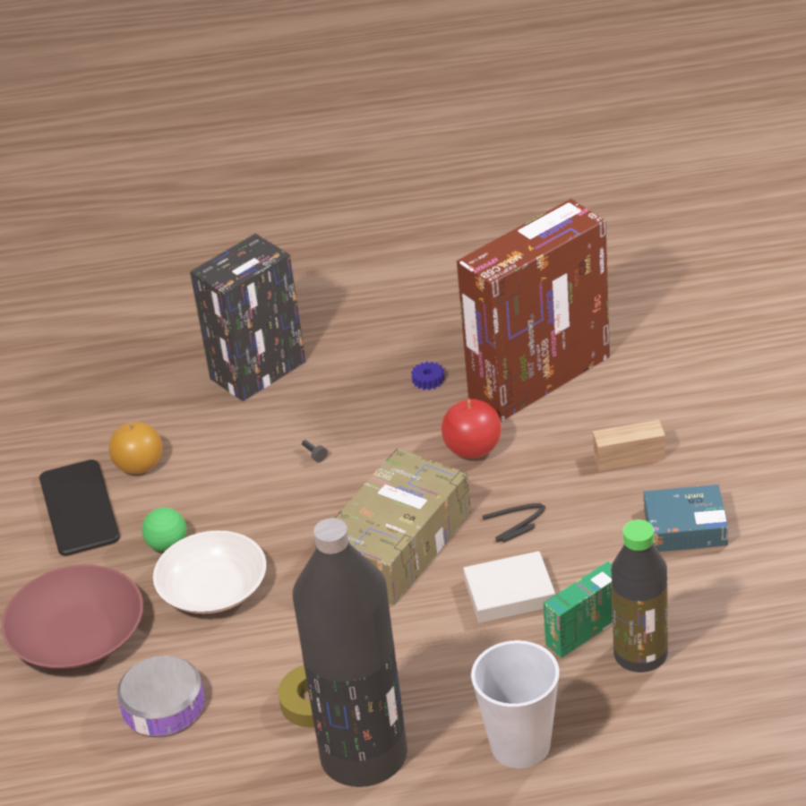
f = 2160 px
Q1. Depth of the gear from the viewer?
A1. 8.5 feet

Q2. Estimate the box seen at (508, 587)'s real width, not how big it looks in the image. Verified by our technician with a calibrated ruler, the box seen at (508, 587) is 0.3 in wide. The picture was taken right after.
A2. It looks closer to 0.3 feet, so I'd double-check that 0.3 in.

